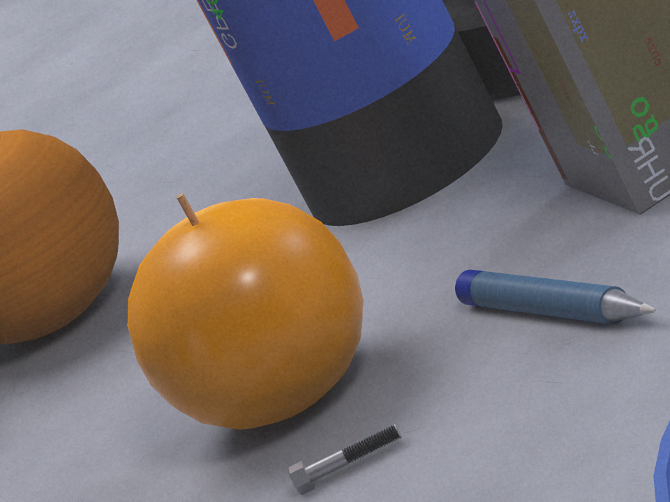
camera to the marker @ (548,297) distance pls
About 0.82 metres.
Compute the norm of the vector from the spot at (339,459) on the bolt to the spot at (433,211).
About 0.165 metres.
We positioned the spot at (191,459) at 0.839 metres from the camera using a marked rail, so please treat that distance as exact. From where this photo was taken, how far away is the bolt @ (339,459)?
About 0.78 metres.
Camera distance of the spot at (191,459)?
0.839 metres.
